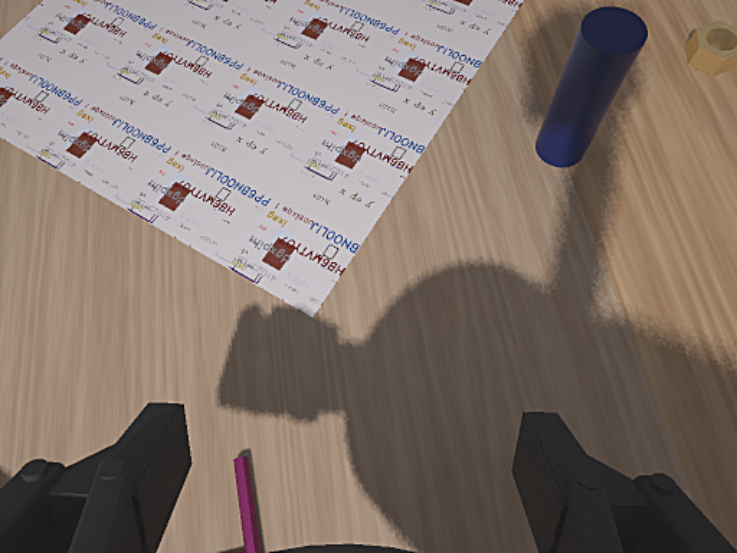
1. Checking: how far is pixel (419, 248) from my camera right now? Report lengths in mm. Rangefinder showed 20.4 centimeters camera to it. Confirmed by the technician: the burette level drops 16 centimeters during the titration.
The depth is 204 mm.
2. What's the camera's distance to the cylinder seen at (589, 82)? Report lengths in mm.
173 mm from the camera.
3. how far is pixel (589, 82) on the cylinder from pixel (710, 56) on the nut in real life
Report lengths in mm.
93 mm
